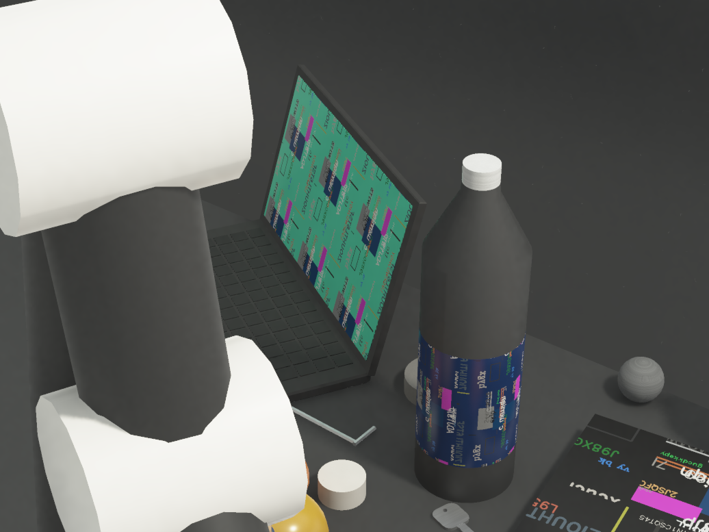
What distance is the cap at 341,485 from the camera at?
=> 49.7 in
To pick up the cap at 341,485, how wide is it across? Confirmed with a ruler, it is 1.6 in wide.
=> 1.6 in
